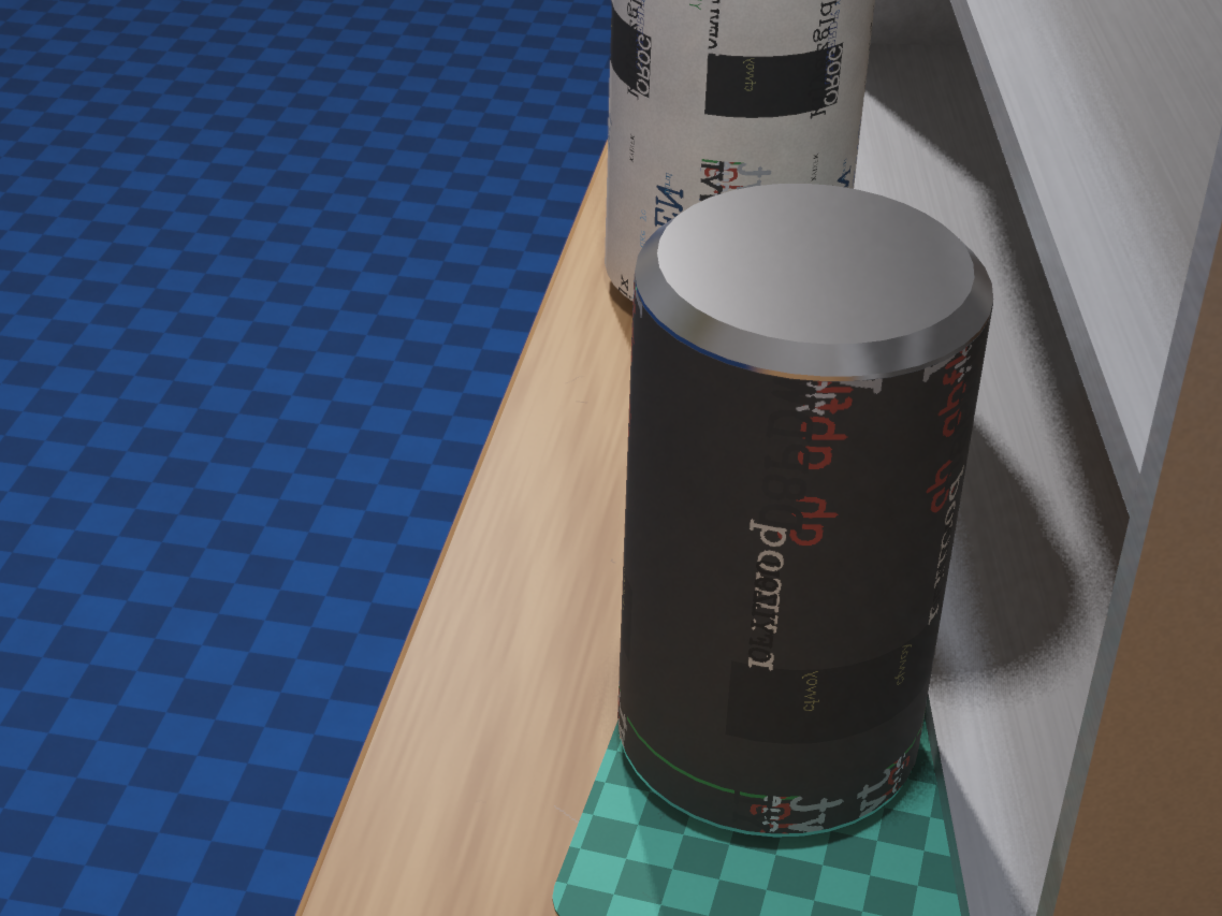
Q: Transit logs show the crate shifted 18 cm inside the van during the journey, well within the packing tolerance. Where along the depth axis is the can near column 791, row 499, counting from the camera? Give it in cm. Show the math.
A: Actual size ≈ 6.4 cm
Opposite edges: (626, 482), (954, 537)
Apparent size = √((954 - 626)² + (537 - 482)²) = 333 px
Focal length ≈ 1910 px
Distance = focal length × actual size / apparent size = 1910 × 6.4 / 333 = 36.7 cm
